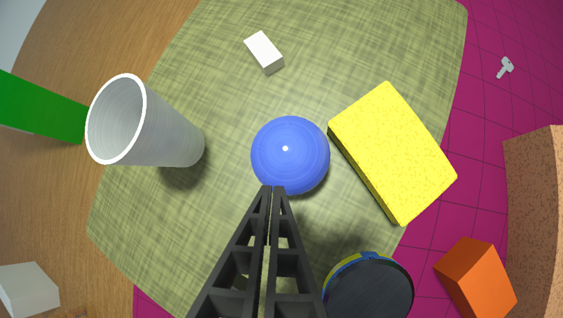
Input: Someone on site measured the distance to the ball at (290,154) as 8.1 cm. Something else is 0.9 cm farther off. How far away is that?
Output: 9 cm
